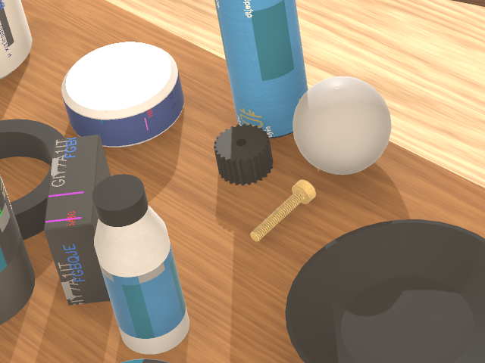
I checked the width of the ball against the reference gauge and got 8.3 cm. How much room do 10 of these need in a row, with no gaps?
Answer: 83 cm
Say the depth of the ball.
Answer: ~119.6 cm
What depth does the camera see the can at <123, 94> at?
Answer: ~130.7 cm
